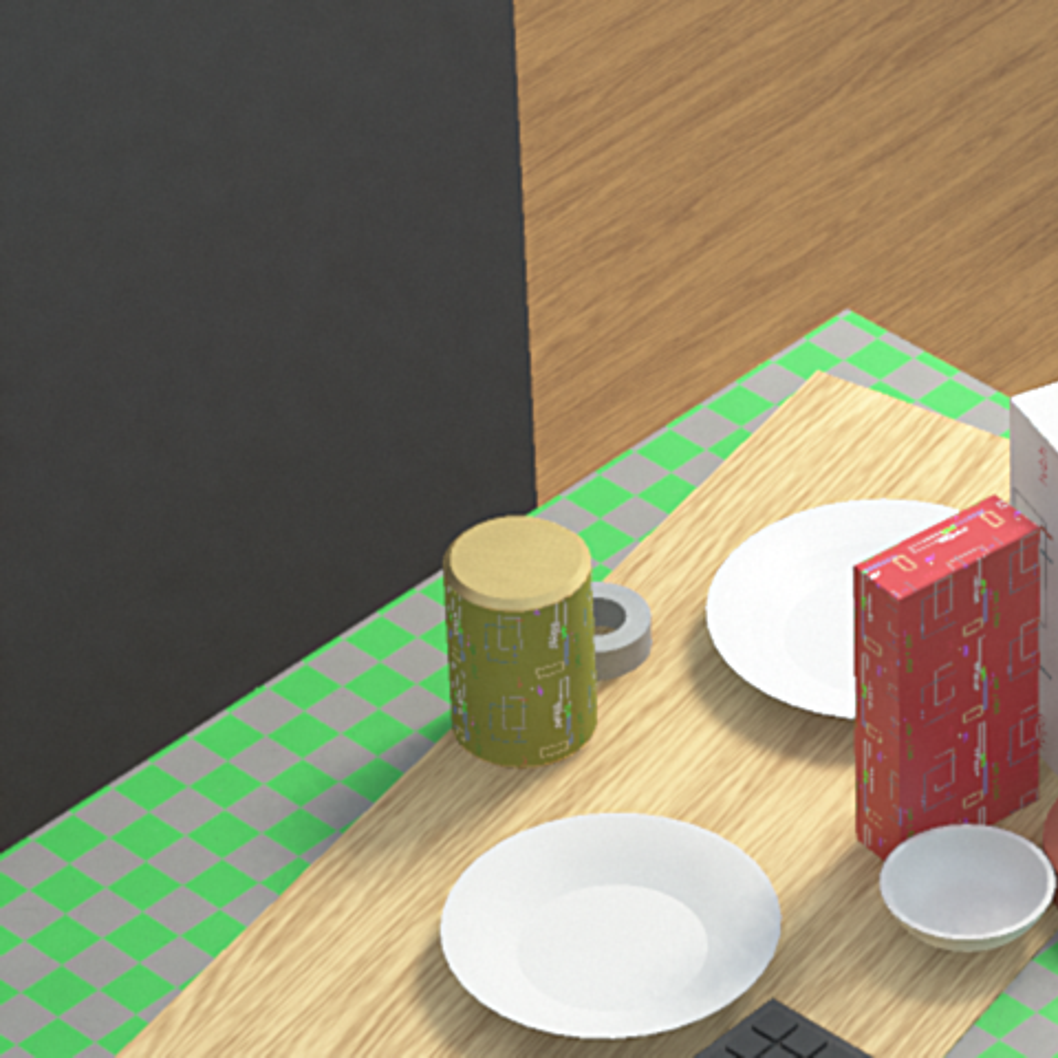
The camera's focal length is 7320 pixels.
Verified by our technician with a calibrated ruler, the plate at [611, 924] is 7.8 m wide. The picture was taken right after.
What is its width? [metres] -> 7.8 m can't be right. It looks like about 0.16 m.
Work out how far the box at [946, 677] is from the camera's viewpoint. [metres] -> 3.57 m
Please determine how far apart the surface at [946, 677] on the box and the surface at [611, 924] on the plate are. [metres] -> 0.21 m
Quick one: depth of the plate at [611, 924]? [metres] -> 3.59 m
